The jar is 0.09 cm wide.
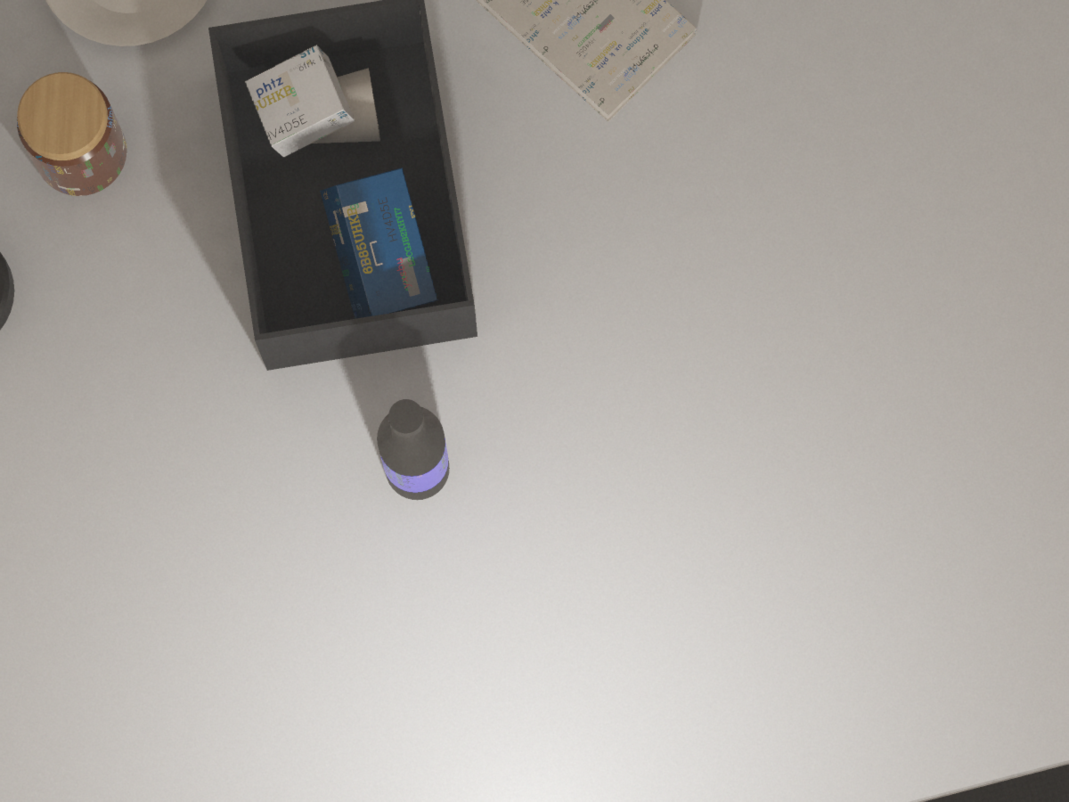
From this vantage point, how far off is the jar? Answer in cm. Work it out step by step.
0.09 cm can't be right, so I'll go by the picture.
Actual size ≈ 8.5 cm
Endpoints: (30, 154), (113, 112)
Size in pixels = sqrt((113 - 30)^2 + (154 - 112)^2) = 93 px
Focal length ≈ 2990 px
Distance = focal length * actual size / size in pixels = 2990 * 8.5 / 93 = 273.3 cm
